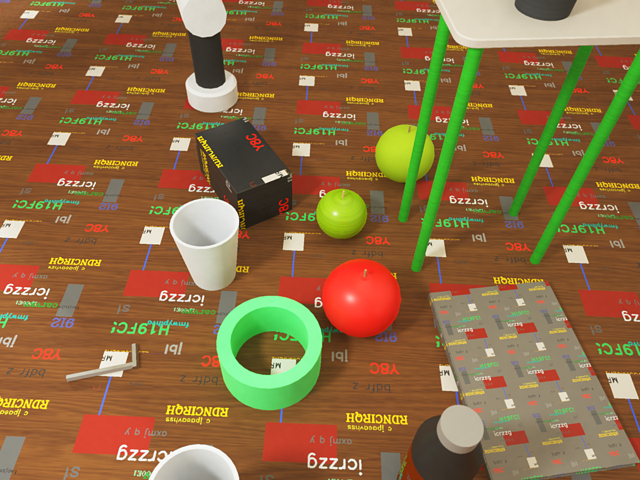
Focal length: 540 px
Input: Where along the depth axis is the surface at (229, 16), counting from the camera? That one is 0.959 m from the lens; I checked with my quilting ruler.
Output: 0.959 m
